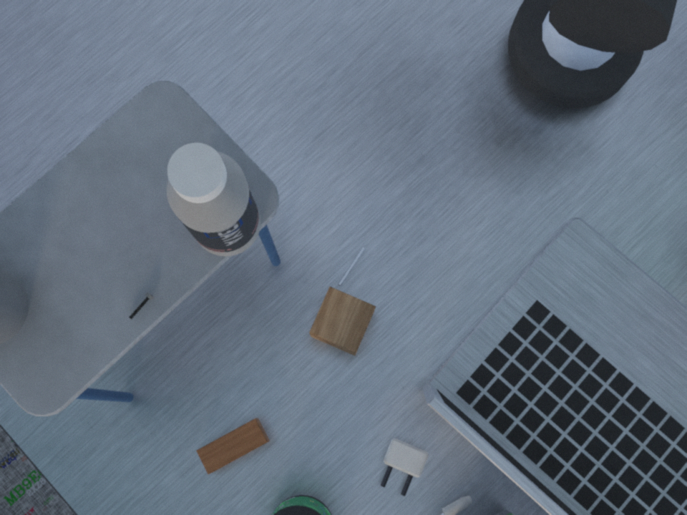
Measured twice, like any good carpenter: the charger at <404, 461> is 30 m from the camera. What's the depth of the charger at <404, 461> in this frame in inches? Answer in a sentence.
About 29.8 inches, going by the photo. Is 30 m a typo?
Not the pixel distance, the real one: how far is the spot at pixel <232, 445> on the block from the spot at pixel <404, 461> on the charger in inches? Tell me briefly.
Roughly 5.8 inches.
